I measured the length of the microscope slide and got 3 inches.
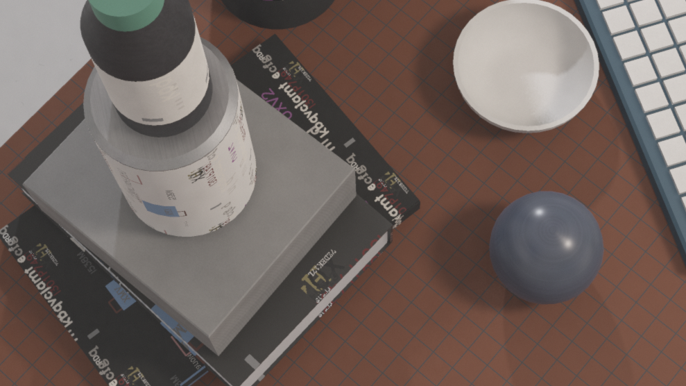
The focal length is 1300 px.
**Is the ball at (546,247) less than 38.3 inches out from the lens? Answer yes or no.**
yes

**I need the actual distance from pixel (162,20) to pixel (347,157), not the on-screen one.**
~11.5 inches

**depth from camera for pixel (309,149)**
~28.5 inches

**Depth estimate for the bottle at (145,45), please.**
~21 inches

